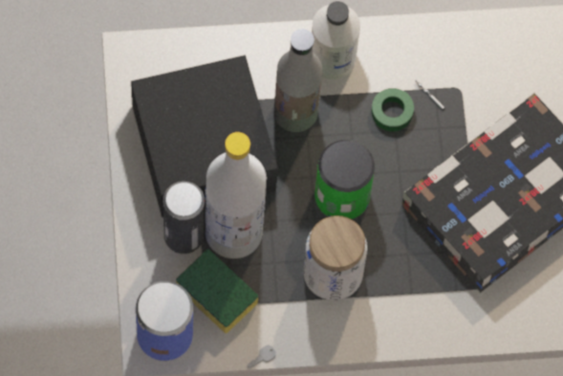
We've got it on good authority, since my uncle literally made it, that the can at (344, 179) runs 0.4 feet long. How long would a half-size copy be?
0.2 feet
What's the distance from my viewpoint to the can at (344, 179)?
14 feet
